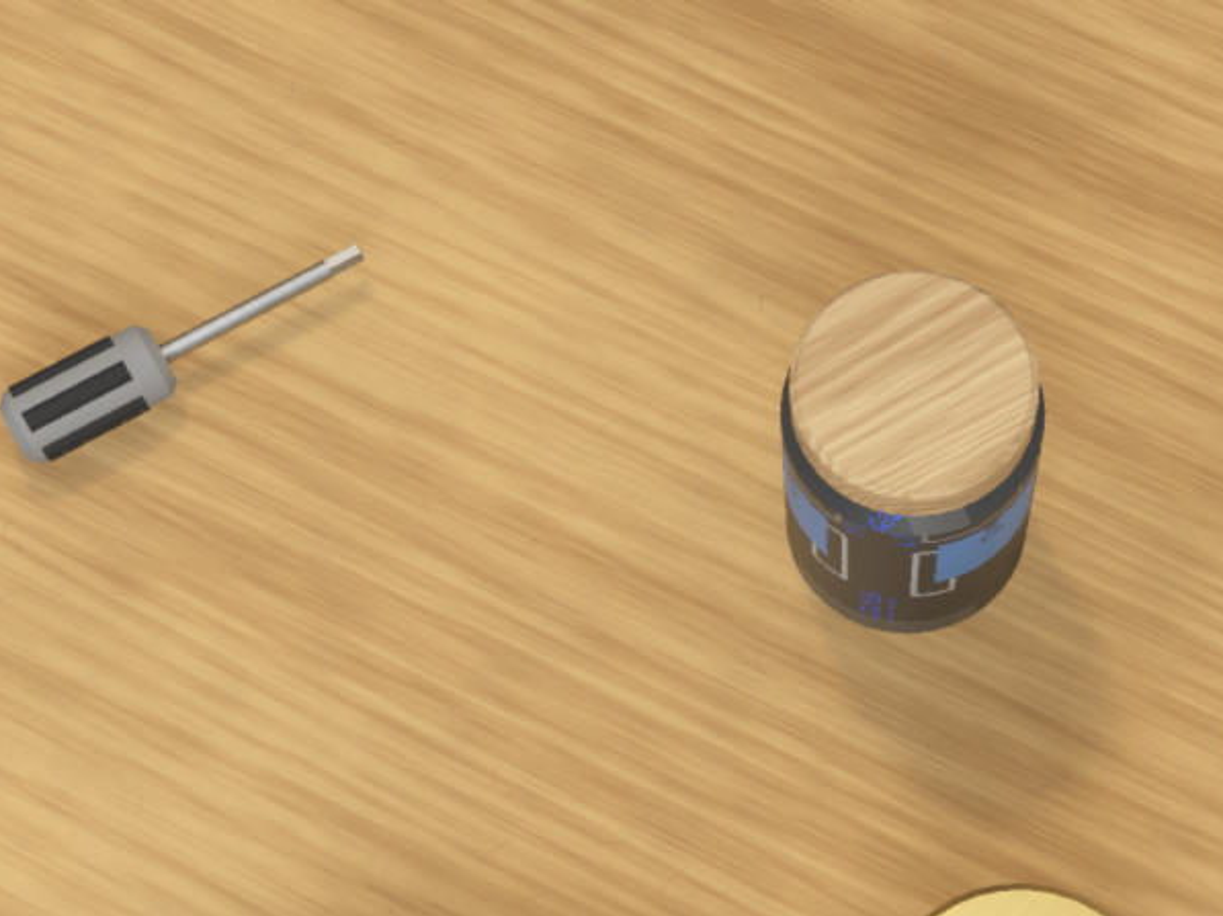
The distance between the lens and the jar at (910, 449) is 26in.
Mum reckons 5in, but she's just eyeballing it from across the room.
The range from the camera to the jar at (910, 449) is 26in.
